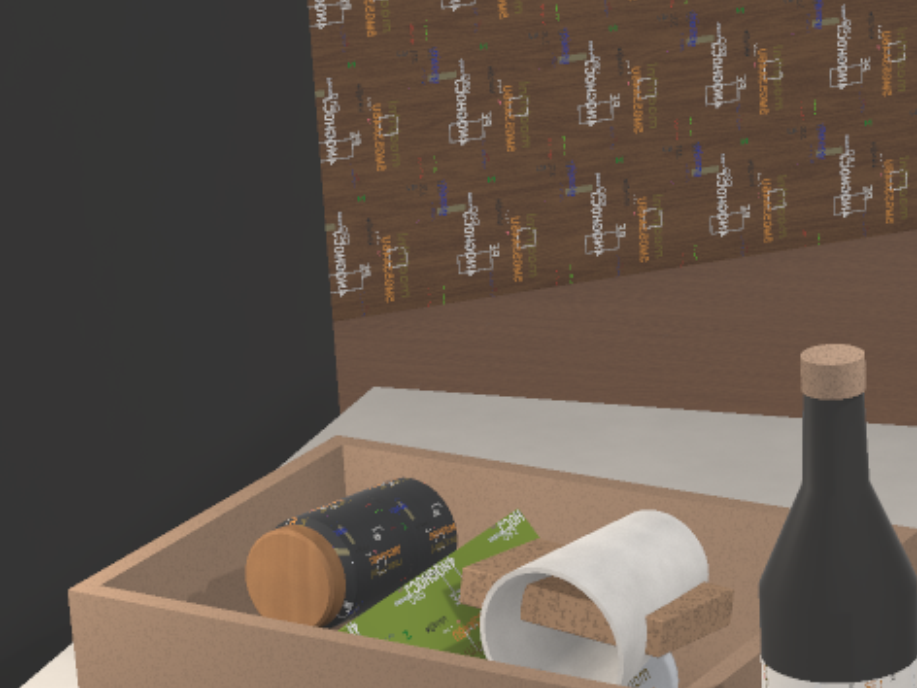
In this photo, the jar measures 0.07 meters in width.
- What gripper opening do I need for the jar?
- 0.07 meters
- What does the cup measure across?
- 0.09 meters
